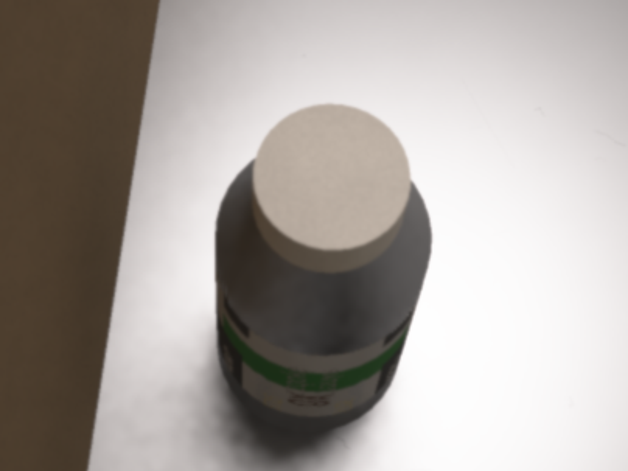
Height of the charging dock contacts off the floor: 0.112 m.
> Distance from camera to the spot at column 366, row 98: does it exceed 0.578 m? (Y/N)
N
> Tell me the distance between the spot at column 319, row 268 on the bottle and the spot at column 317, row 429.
Approx. 0.095 m
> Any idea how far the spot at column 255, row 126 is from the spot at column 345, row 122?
Approx. 0.118 m
